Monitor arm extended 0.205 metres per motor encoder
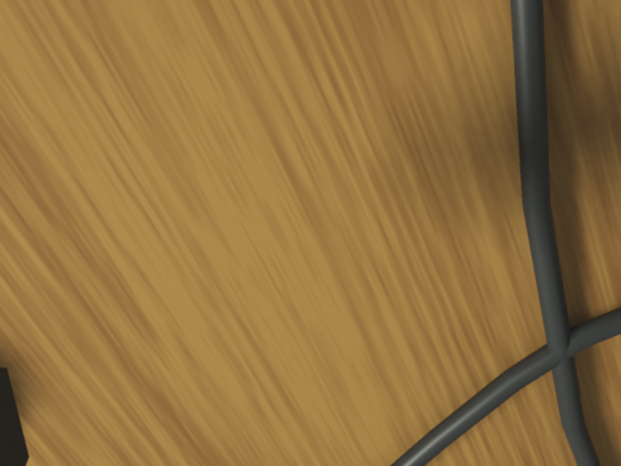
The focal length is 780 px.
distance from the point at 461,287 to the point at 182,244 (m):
0.061
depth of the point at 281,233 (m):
0.162
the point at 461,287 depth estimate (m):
0.169
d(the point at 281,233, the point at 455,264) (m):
0.038
